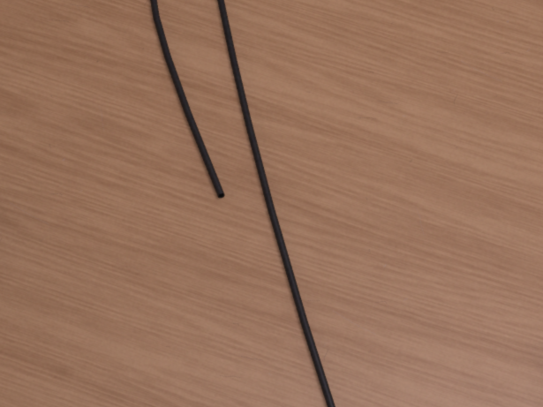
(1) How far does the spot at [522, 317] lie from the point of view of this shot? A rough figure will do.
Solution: around 1.3 m
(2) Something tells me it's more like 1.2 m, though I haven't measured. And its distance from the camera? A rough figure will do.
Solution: around 1.3 m
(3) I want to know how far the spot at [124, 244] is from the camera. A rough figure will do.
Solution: around 1.3 m
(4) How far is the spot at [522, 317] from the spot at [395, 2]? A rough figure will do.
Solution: around 0.2 m
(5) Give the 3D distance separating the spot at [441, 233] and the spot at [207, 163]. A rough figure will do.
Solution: around 0.1 m
